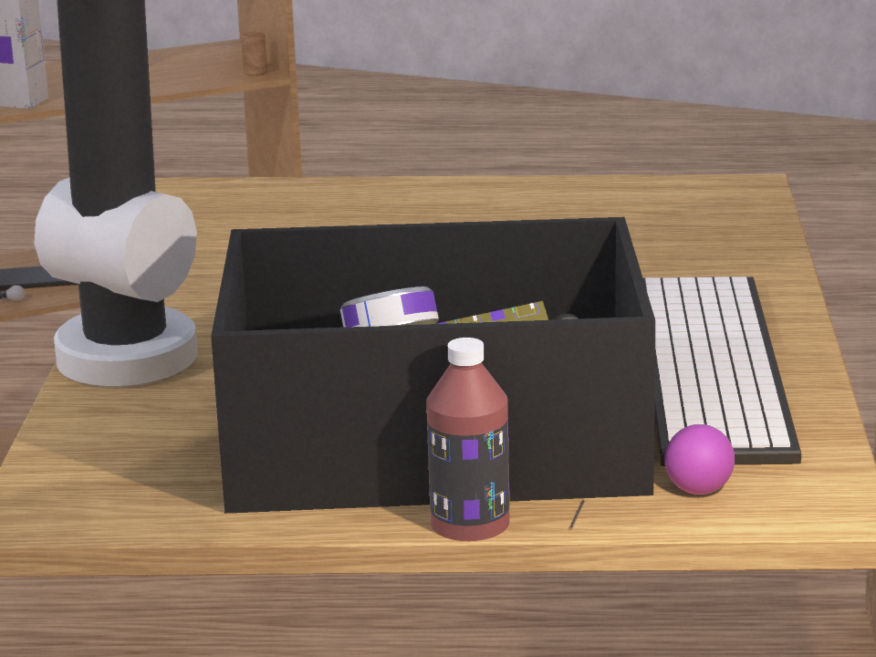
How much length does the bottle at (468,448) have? about 0.18 m
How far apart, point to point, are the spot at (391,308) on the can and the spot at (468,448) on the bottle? about 0.16 m
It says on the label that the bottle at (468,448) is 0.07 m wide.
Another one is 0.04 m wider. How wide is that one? 0.11 m
